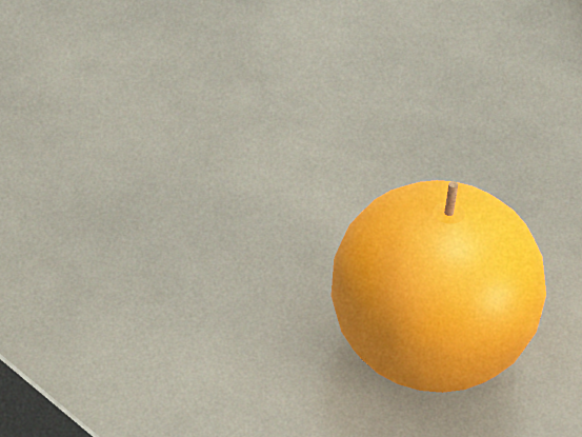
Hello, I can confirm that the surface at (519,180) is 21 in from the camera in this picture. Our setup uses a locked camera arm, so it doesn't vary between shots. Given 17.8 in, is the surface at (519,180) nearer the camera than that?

nope

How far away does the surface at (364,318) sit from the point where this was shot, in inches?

16.3 in

